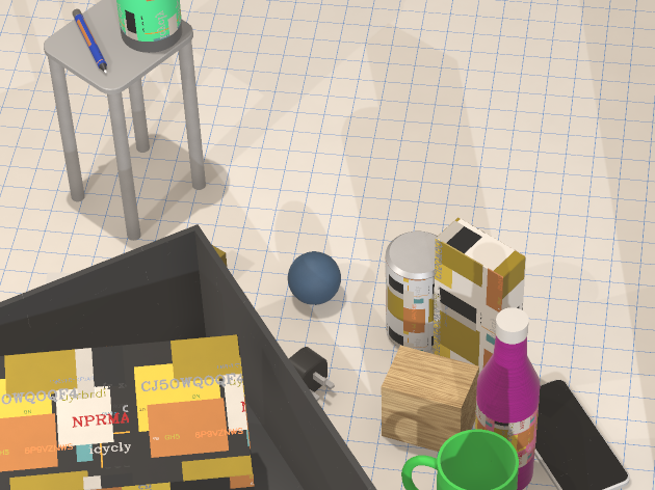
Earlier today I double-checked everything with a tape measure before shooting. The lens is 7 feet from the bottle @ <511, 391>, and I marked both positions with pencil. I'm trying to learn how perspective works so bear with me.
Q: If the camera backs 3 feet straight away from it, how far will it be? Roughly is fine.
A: 10 feet.
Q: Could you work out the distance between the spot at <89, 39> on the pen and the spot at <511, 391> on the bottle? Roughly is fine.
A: 2 feet.
